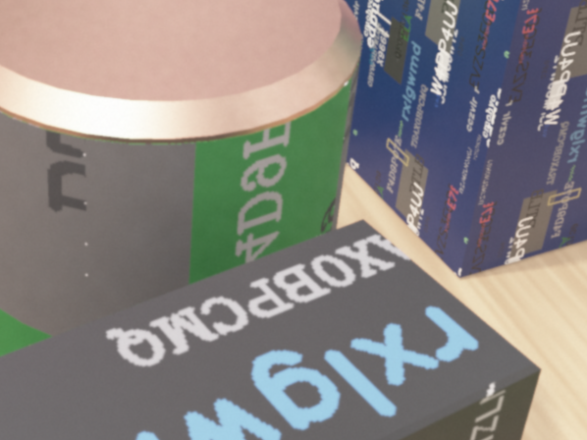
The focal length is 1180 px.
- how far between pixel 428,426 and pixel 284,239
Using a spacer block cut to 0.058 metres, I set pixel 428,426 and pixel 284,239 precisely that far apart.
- 0.058 metres
